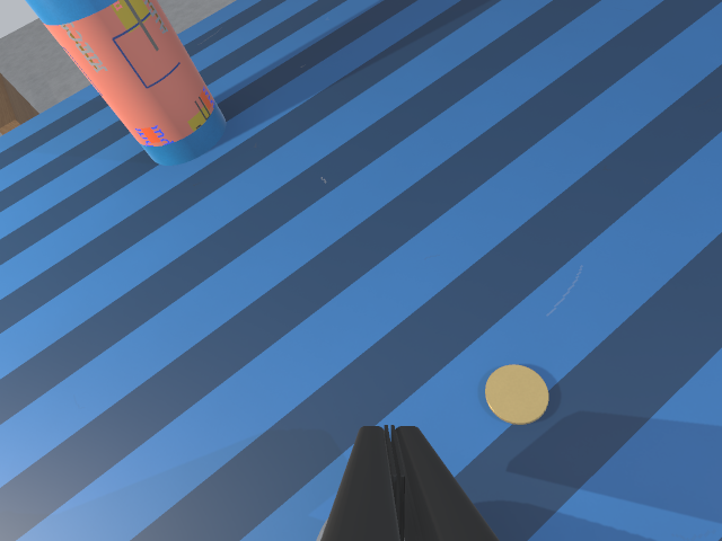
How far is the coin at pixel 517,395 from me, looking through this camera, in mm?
147 mm.
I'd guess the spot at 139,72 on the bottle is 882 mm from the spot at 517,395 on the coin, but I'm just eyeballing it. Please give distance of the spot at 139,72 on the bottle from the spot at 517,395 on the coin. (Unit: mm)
230 mm.
